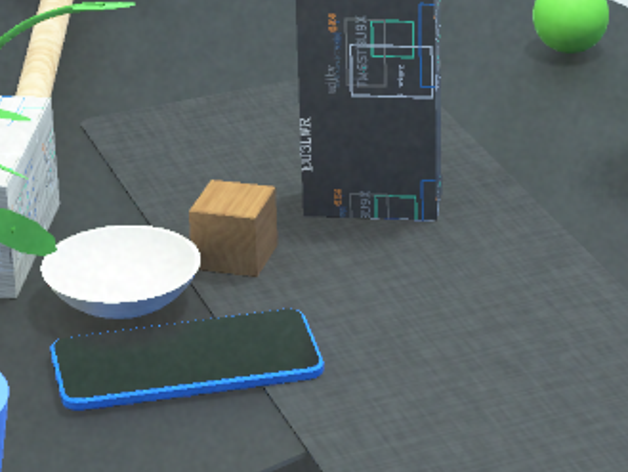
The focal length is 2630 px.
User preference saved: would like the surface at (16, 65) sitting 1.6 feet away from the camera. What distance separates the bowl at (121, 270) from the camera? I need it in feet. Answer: 5.5 feet or so.
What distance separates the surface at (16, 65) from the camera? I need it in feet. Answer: 6.5 feet or so.
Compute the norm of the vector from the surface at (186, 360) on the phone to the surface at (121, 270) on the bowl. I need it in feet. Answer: Looks like 0.4 feet.
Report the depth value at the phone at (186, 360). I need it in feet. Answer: Depth: 5.2 feet.
